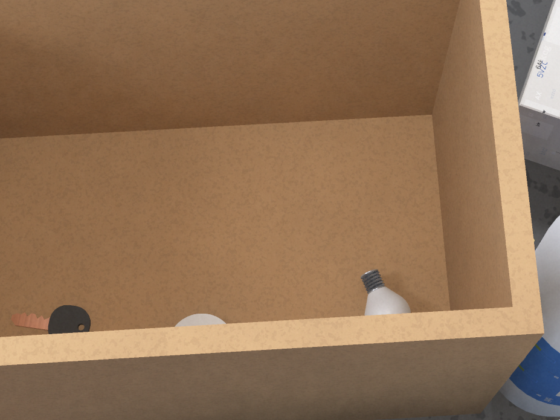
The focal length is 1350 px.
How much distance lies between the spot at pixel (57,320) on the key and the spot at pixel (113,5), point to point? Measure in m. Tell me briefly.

About 0.216 meters apart.

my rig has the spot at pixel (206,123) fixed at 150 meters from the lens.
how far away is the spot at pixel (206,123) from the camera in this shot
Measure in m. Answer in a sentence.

It looks closer to 0.834 meters, so I'd double-check that 150 meters.

